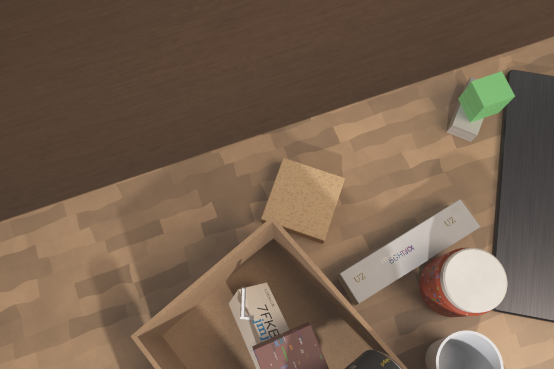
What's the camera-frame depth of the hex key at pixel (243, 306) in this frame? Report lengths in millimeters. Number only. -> 599
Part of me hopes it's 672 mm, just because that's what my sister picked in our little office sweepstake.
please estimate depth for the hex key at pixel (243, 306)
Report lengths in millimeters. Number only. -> 599
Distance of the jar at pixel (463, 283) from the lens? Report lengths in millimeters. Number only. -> 581
